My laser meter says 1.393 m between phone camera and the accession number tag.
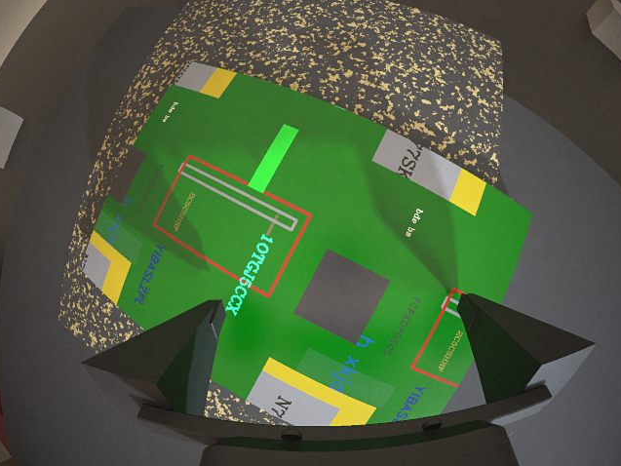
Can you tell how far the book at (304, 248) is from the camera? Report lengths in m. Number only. 0.122
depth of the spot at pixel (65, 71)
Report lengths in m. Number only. 1.082
